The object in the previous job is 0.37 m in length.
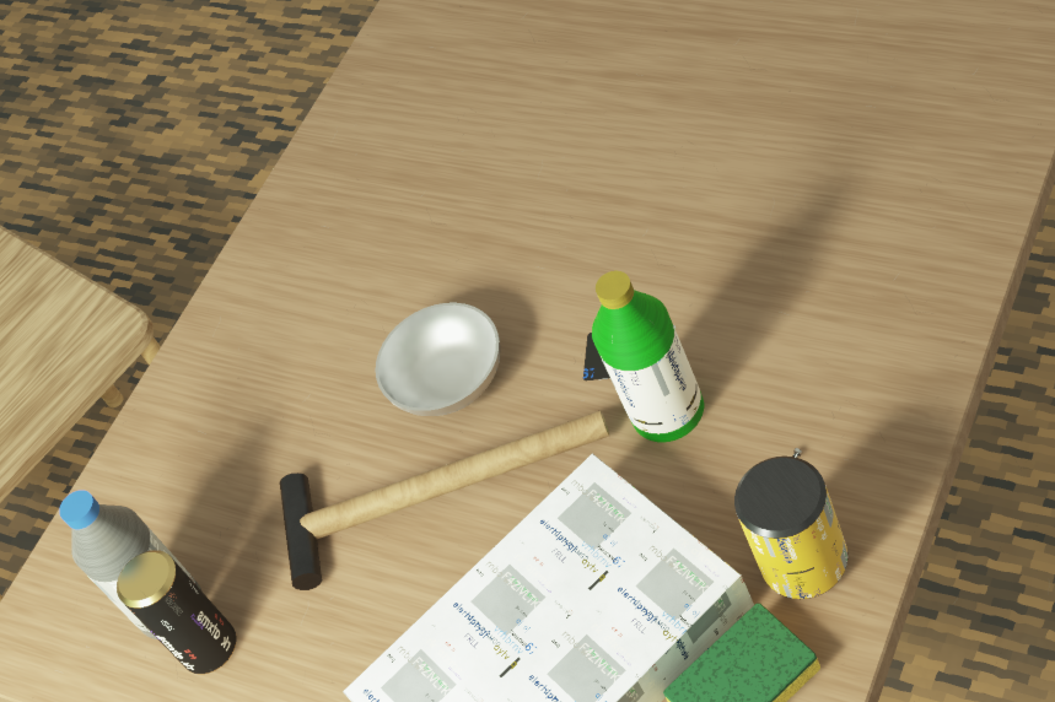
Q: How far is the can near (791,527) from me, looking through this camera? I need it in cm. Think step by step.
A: Actual size ≈ 7.3 cm
Endpoints: (749, 544), (834, 510)
Size in pixels = sqrt((834 - 749)^2 + (544 - 510)^2) = 92 px
Focal length ≈ 1880 px
Depth = focal length * actual size / size in pixels = 1880 * 7.3 / 92 = 149.2 cm
